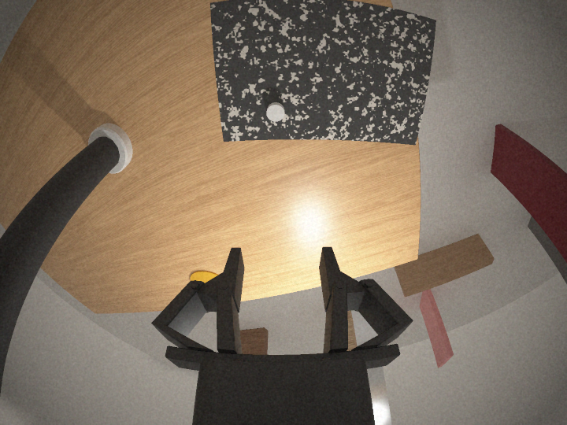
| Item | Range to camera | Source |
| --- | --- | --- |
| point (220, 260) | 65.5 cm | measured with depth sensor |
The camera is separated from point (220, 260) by 65.5 cm.
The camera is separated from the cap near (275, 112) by 38.1 cm.
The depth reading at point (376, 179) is 48.6 cm.
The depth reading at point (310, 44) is 32 cm.
